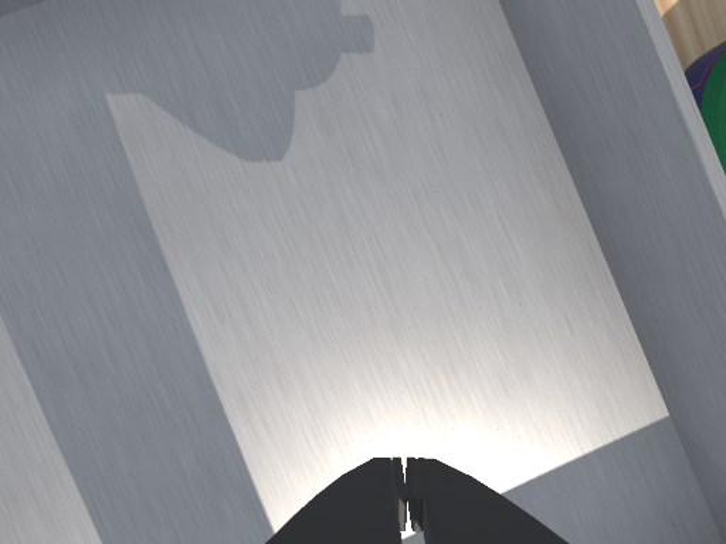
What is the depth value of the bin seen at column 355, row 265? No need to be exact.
Around 0.24 m.
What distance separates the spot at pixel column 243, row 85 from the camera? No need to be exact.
Around 0.24 m.
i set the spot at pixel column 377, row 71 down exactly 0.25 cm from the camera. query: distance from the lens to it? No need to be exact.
I think there's been a mix-up: it looks like 0.25 m, not 0.25 cm.
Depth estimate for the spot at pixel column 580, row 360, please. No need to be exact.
Around 0.25 m.
